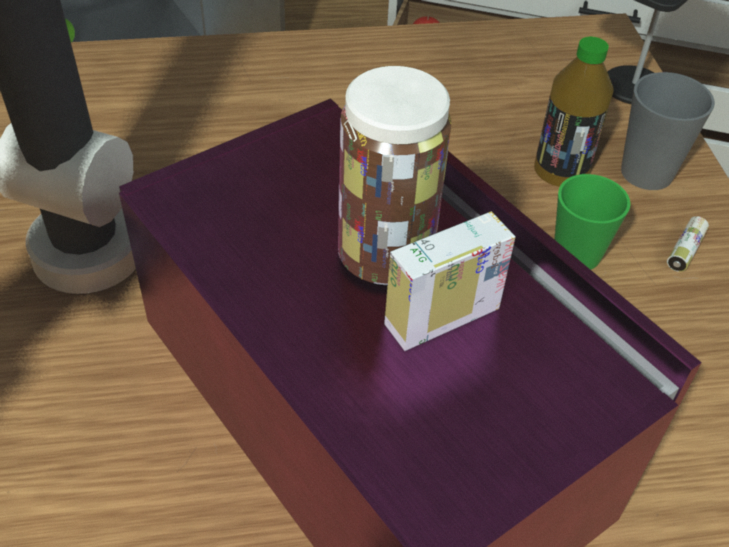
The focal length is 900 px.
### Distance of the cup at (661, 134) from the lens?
Roughly 94.9 centimetres.

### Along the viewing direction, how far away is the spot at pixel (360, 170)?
Roughly 60.3 centimetres.

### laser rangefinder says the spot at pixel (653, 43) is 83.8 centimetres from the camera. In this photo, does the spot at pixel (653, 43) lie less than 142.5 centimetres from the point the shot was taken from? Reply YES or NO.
YES.

